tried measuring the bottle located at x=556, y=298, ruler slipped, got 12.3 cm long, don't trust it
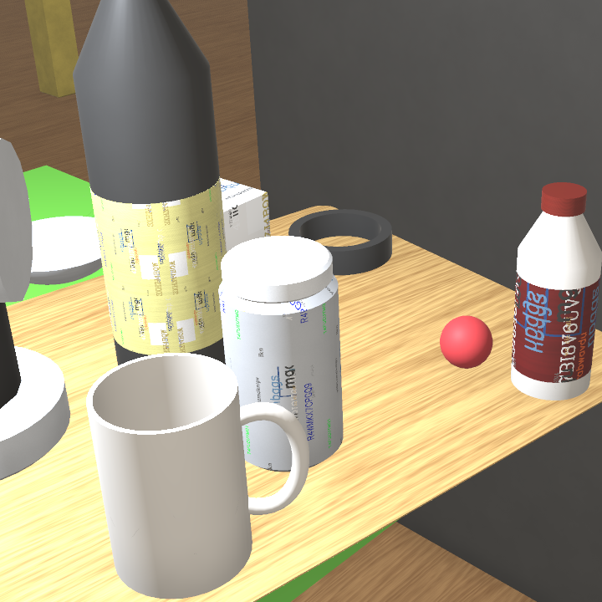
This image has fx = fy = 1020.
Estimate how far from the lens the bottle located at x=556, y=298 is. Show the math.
Physical size ≈ 15.7 cm
Endpoints: (550, 400), (564, 182)
Size in pixels = √((564 - 550)² + (400 - 182)²) = 218 px
Depth = focal length × physical size / size in pixels = 1020 × 15.7 / 218 = 73.5 cm
